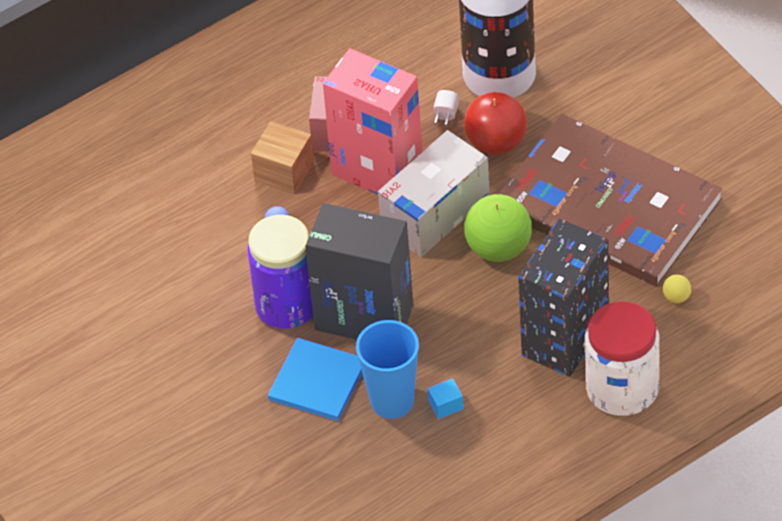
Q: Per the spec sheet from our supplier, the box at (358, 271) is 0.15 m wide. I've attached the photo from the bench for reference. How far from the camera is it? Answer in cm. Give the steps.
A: Physical span = 15.0 cm (as stated)
Endpoints: (309, 273), (409, 266)
Span in the image = √((409 − 309)² + (273 − 266)²) = 100 px
Focal length ≈ 3920 px
Depth = focal length × physical span / span in the image = 3920 × 15.0 / 100 = 588.0 cm
